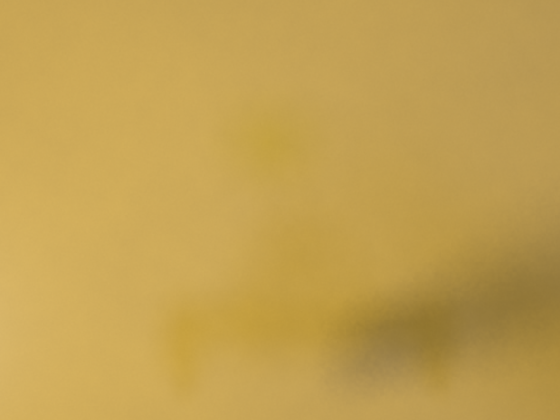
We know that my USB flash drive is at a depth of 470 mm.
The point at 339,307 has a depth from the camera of 174 mm.
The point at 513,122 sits 168 mm from the camera.
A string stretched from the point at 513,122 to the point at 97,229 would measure 129 mm.
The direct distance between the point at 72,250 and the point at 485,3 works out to 142 mm.
